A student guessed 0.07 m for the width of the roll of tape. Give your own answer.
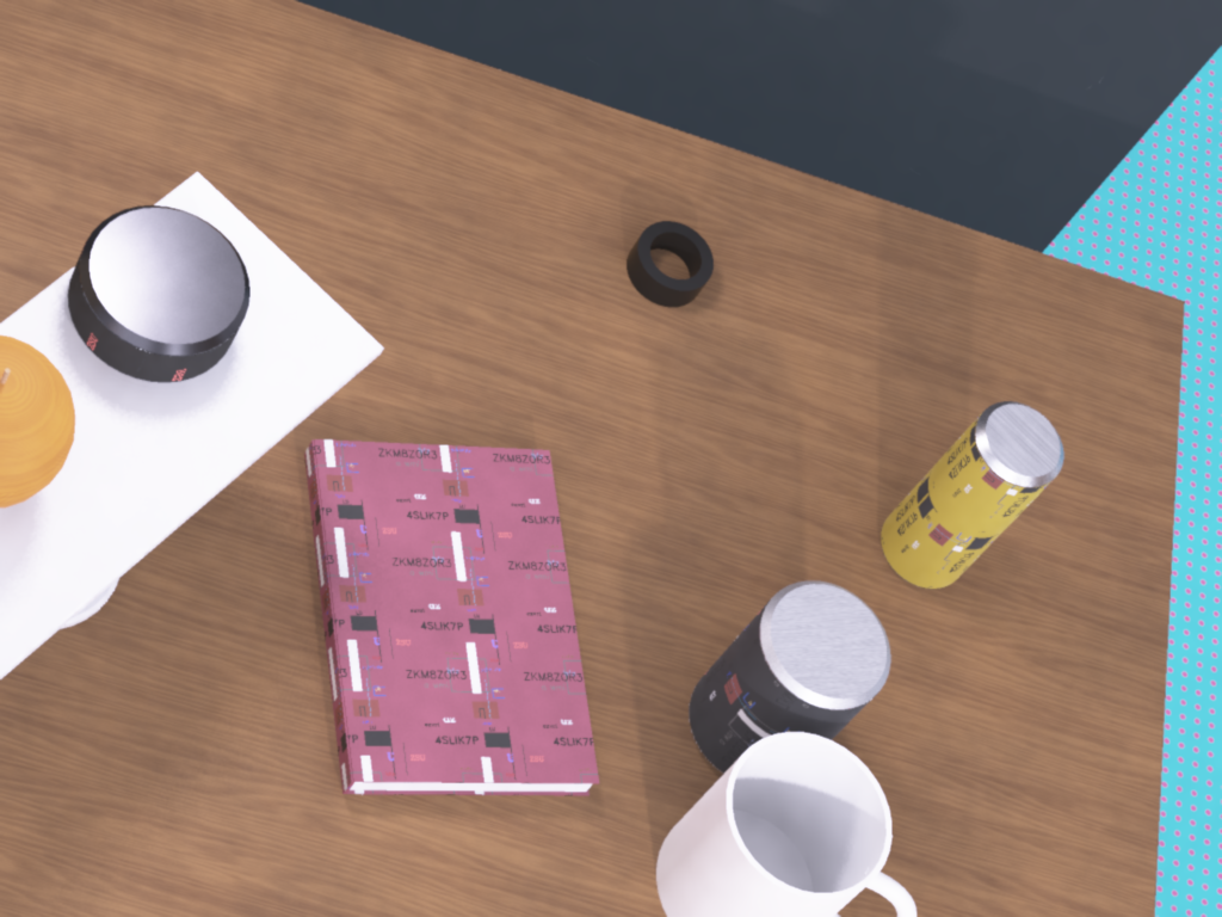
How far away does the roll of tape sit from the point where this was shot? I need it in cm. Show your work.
True size ≈ 4.7 cm
Edges: (636, 241), (703, 286)
Apparent size = √((703 − 636)² + (286 − 241)²) = 81 px
Focal length ≈ 3450 px
Distance from the camera = focal length × true size / apparent size = 3450 × 4.7 / 81 = 200.2 cm
